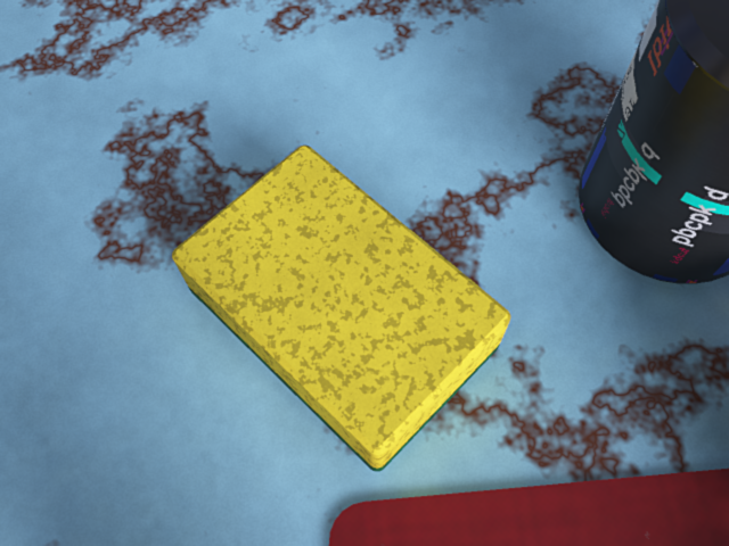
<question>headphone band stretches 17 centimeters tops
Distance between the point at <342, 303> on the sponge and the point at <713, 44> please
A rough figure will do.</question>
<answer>About 14 centimeters.</answer>
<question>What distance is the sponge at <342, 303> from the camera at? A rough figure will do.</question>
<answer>About 25 centimeters.</answer>
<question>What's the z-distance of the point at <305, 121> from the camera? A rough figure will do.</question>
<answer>About 32 centimeters.</answer>
